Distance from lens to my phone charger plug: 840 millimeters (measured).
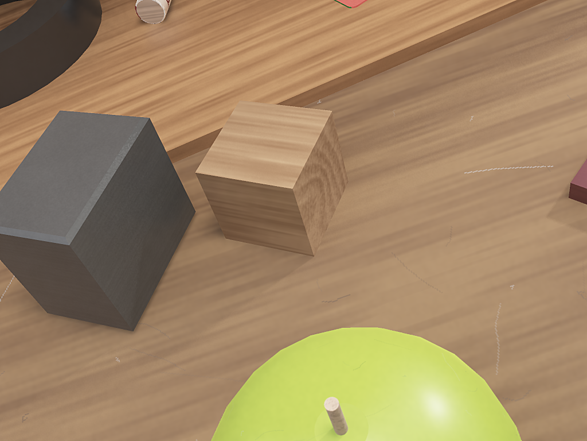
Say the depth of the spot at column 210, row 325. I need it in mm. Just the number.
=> 223
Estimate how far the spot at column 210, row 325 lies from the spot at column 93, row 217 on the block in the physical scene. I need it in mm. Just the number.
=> 51
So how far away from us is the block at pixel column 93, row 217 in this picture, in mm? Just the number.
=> 201
